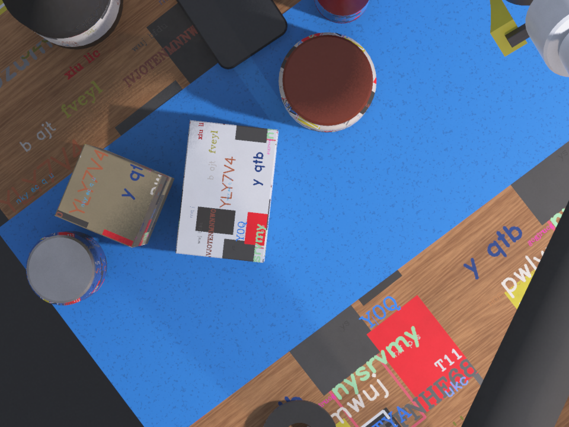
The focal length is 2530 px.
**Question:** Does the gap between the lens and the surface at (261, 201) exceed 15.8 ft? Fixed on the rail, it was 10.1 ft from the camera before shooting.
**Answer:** nope

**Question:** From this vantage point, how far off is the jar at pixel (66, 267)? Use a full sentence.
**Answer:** The z-distance from the camera to the jar at pixel (66, 267) is 9.9 ft.

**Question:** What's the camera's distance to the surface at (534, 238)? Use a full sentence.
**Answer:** The camera is separated from the surface at (534, 238) by 10.4 ft.

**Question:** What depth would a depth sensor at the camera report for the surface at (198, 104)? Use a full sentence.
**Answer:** The distance from the camera to the surface at (198, 104) is 10.4 ft.

